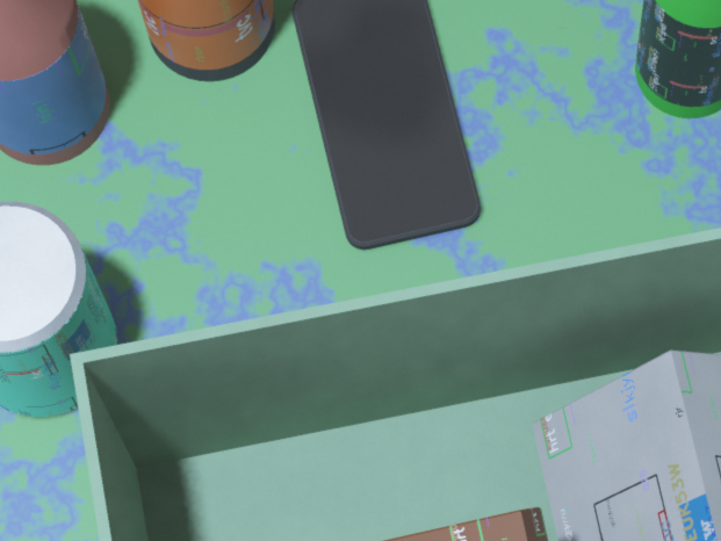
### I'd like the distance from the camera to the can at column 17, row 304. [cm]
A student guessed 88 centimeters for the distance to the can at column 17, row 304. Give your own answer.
112.9

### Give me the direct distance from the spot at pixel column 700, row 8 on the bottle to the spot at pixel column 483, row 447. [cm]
24

